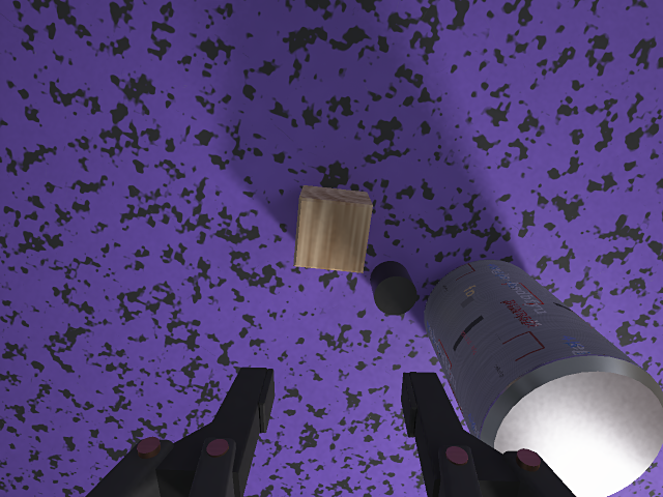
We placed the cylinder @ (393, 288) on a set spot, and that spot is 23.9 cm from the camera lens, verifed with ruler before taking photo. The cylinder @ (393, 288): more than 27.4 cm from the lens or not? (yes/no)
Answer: No.
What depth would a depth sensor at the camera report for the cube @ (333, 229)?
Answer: Approx. 21.3 cm.
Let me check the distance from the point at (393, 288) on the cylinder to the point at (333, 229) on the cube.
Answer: Approx. 5.6 cm.
